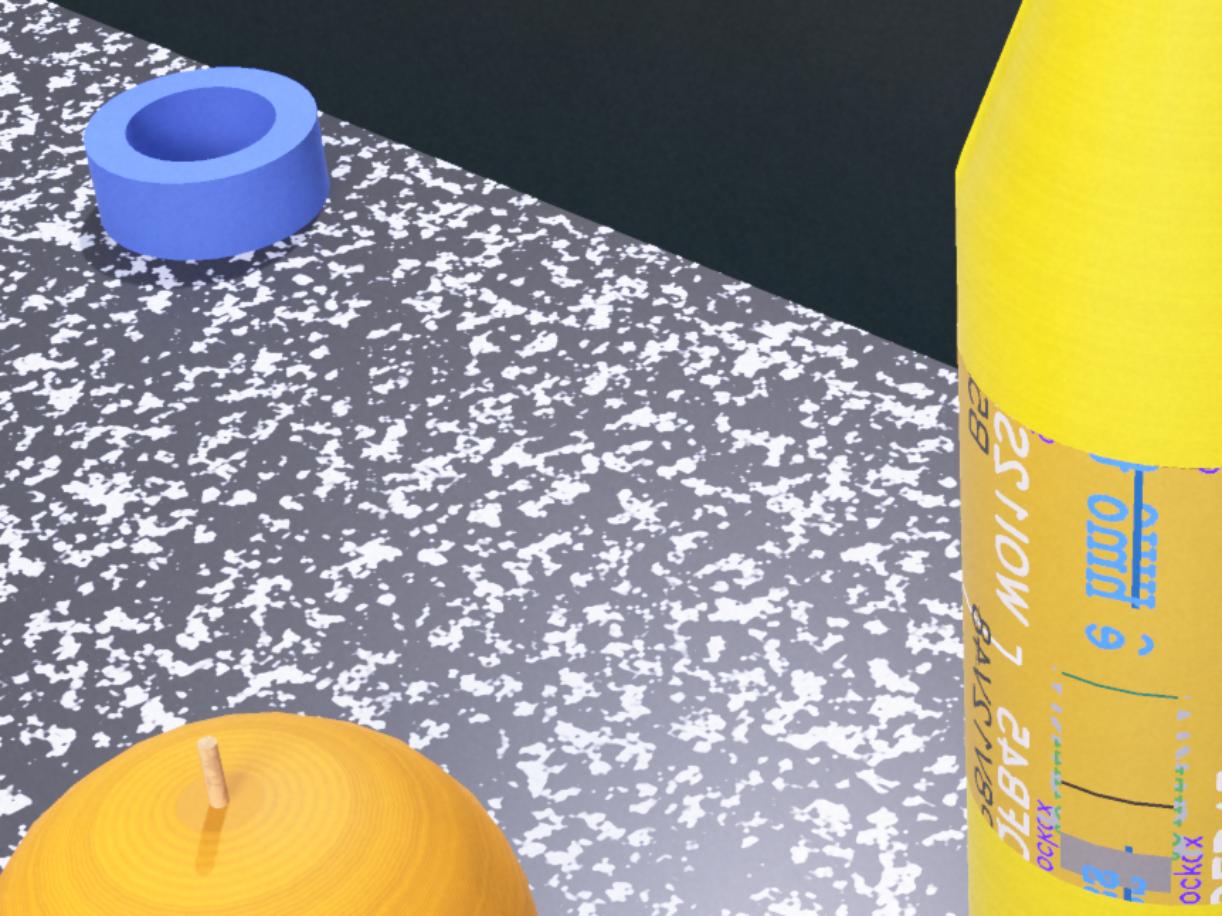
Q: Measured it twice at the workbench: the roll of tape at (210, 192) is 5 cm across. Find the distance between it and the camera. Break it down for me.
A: Actual size = 5.0 cm, as given
Edge pixels: (93, 182), (322, 144)
Size in the image = √((322 - 93)² + (182 - 144)²) = 232 px
Focal length ≈ 2880 px
Depth = focal length × actual size / size in the image = 2880 × 5.0 / 232 = 62.1 cm
